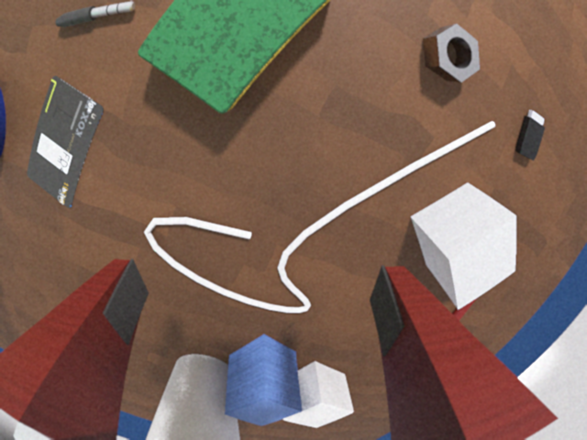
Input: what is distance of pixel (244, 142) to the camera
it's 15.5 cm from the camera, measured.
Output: 15.5 cm
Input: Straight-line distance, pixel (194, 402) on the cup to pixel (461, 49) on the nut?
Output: 33.6 cm
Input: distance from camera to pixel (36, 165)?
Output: 14 cm
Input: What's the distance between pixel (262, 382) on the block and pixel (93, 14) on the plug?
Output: 28.5 cm
